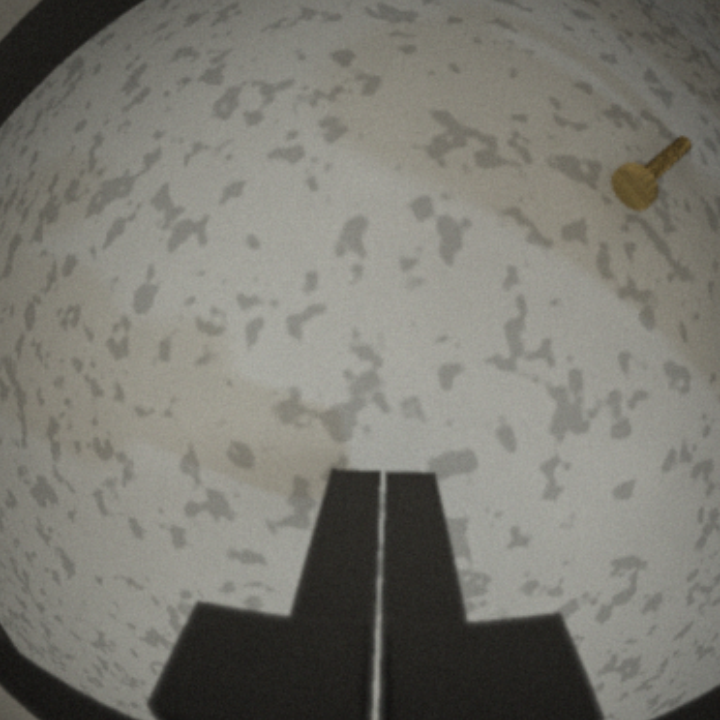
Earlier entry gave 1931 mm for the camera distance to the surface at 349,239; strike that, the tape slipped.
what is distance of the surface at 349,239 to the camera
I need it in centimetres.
9.1
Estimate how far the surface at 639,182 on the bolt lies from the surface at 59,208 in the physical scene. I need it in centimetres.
20
